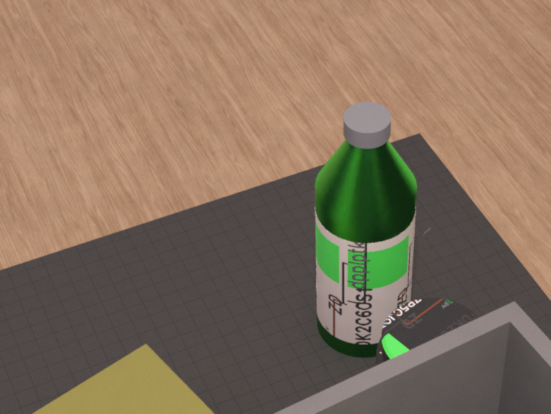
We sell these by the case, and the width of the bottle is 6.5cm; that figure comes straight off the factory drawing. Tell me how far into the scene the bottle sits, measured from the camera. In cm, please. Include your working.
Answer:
Physical span = 6.5 cm (given)
Endpoints: (315, 230), (414, 230)
Apparent span = 414 - 315 = 99 px
Focal length: about 1400 px
Depth = focal length * physical span / apparent span = 1400 * 6.5 / 99 = 91.9 cm
